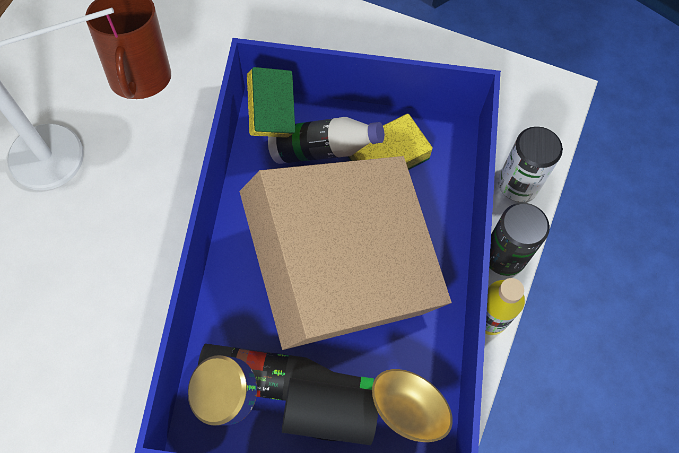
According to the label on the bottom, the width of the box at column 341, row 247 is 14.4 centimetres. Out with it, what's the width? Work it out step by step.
True span ≈ 14.4 cm (given)
There's nothing to calculate: the width is 14.4 cm.
